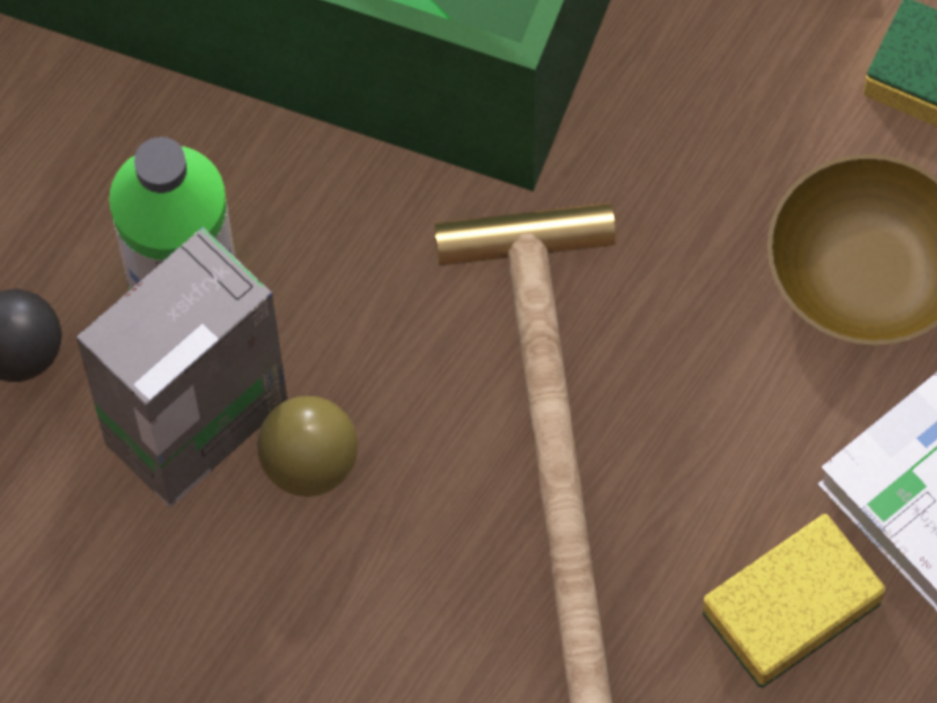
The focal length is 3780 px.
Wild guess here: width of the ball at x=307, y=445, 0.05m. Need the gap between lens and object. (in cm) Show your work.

Actual size ≈ 5.9 cm
Endpoints: (258, 446), (357, 446)
Apparent size = 357 − 258 = 99 px
Distance = focal length × actual size / apparent size = 3780 × 5.9 / 99 = 225.3 cm
